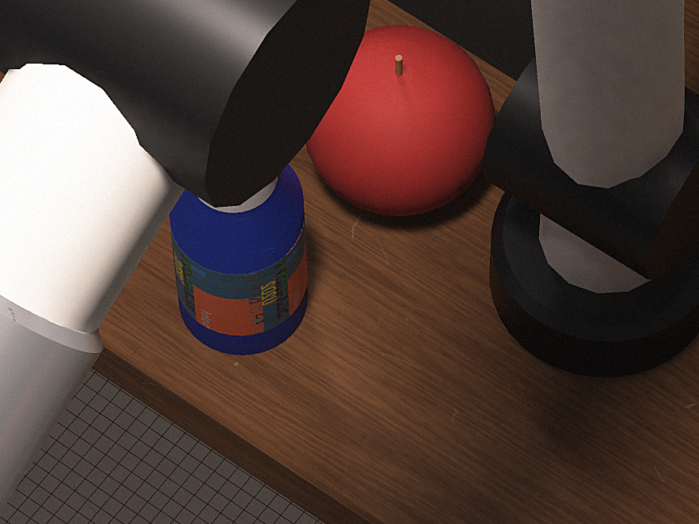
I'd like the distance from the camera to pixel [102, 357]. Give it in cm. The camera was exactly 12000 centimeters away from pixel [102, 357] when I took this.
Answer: About 132.6 centimeters, going by the photo. Is 12000 centimeters a typo?
